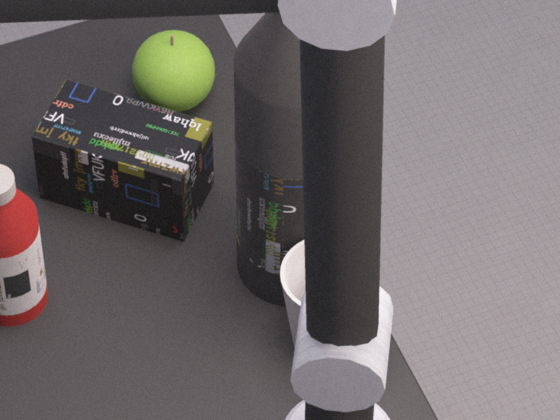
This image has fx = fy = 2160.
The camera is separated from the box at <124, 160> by 1.67 meters.
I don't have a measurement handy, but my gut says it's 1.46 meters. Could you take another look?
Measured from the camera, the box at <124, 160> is 1.67 meters away.
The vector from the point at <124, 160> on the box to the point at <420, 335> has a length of 0.82 meters.
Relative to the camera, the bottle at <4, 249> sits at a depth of 1.59 meters.
